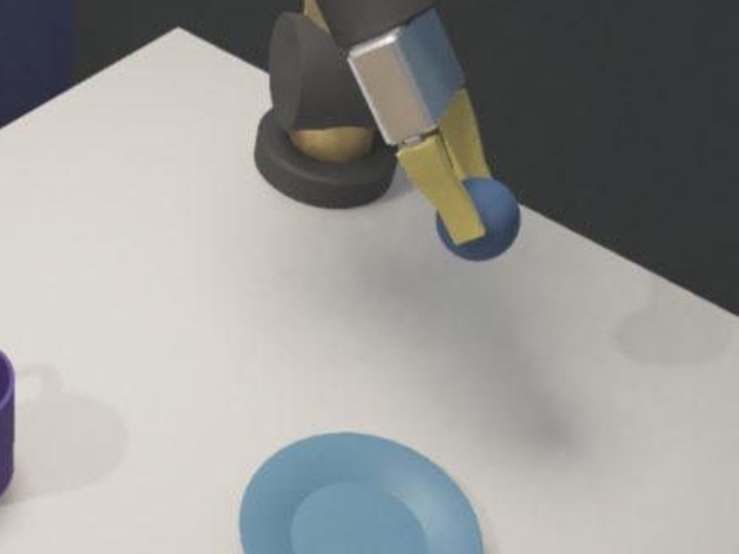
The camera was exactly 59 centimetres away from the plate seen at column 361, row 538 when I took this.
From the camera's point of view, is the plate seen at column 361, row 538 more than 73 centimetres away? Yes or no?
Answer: no
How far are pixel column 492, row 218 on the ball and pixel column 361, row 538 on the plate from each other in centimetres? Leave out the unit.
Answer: 17
